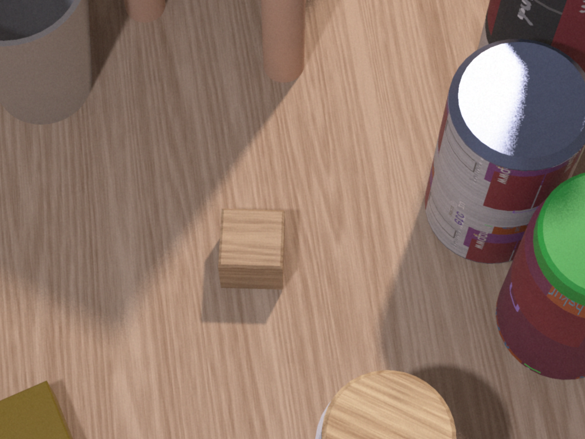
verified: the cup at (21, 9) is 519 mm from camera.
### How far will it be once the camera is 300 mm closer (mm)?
219 mm

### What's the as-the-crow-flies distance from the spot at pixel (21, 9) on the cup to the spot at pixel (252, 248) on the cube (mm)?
~134 mm

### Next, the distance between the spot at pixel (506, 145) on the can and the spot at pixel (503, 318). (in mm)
~79 mm

